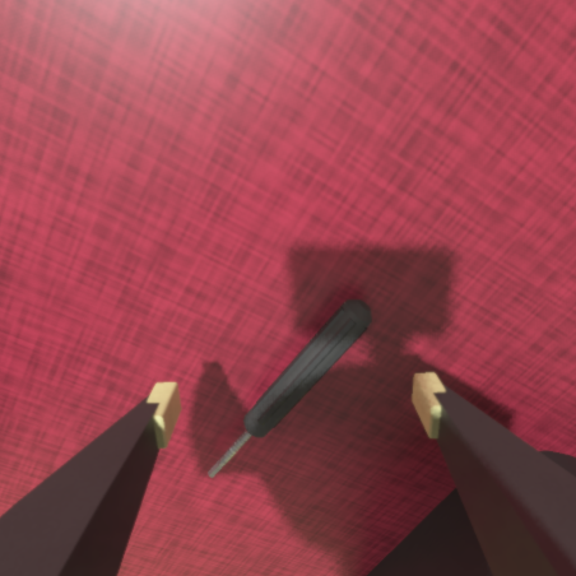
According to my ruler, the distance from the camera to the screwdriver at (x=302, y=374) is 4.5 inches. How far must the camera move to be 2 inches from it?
2.5 inches
